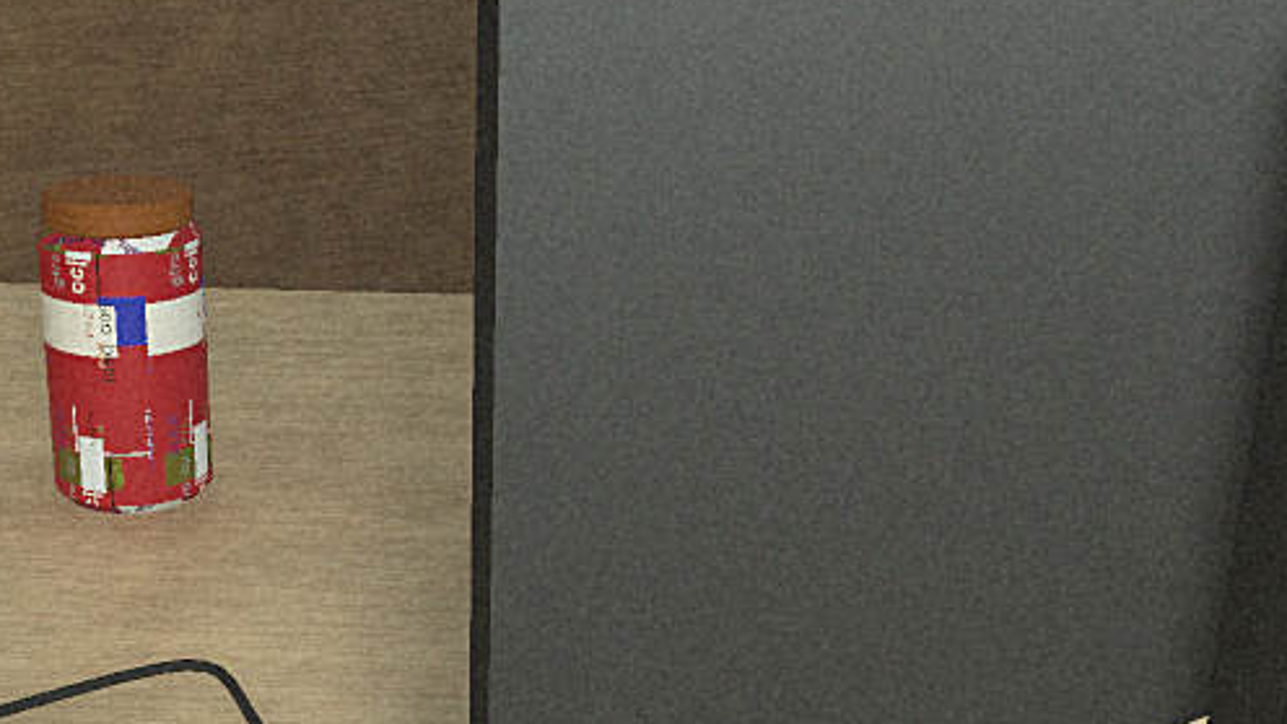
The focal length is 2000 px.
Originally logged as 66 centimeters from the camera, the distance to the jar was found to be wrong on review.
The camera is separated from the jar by 88.2 centimeters.
